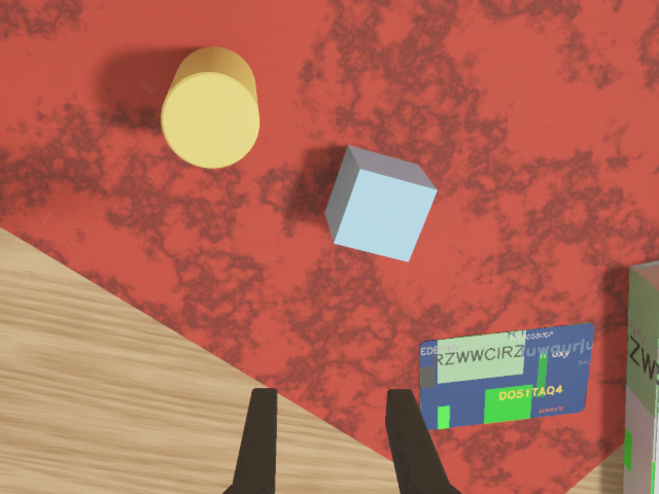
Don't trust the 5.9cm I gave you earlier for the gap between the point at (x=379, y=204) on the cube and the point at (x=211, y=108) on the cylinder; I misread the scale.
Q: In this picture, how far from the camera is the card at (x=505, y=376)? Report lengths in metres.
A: 0.349
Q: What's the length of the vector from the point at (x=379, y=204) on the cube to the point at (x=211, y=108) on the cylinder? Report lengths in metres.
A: 0.078
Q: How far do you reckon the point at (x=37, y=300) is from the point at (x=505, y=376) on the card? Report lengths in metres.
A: 0.225
